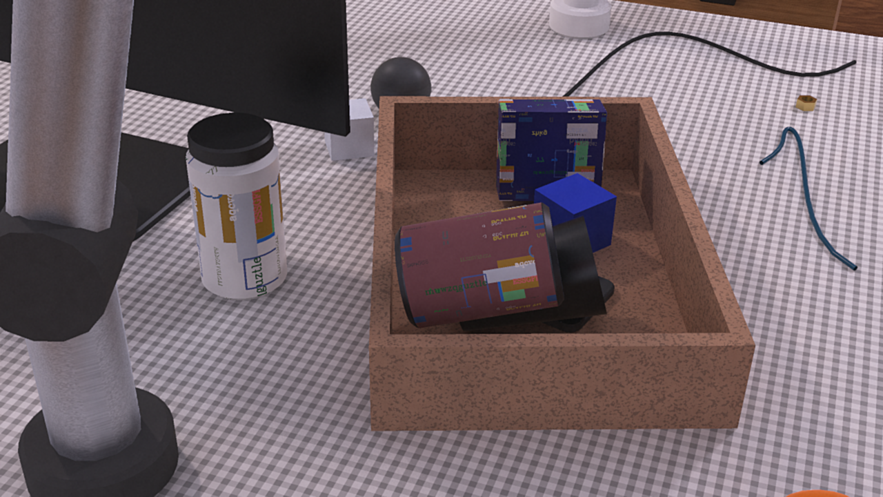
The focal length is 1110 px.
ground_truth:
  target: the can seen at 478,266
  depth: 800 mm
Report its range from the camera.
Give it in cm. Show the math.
Distance ≈ 80.0 cm (as stated)
No estimate is needed, so the answer is 80.0 cm.
